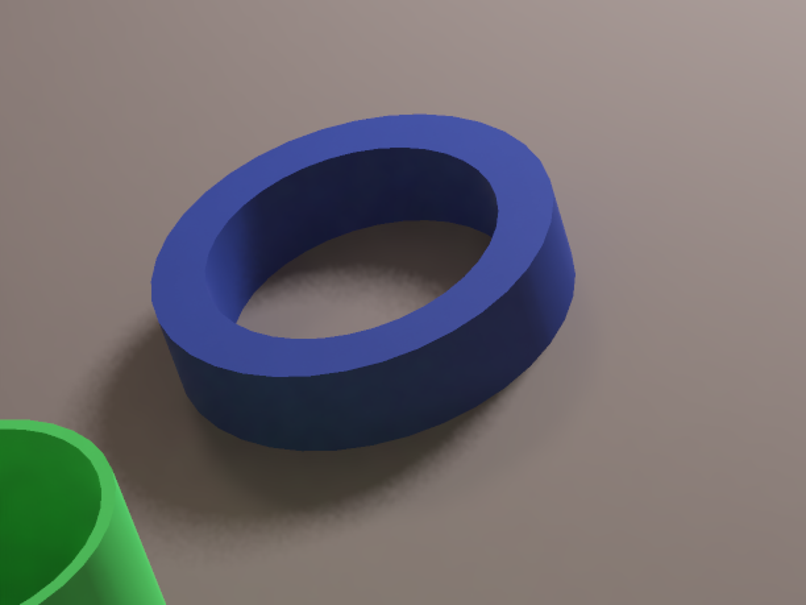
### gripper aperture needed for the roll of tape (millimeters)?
About 102 mm.

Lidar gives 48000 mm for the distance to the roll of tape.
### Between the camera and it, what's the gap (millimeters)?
About 951 mm, going by the photo. Is 48000 mm a typo?

